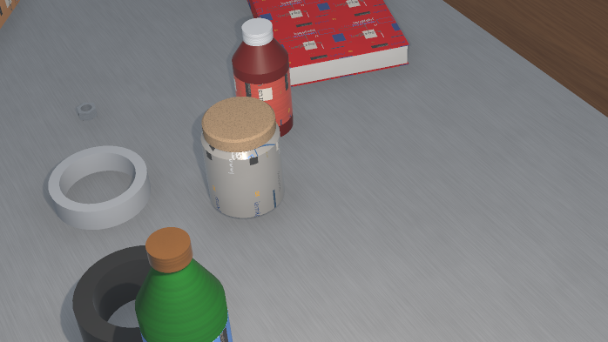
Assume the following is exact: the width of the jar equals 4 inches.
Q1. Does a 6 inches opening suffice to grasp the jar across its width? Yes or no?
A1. Yes

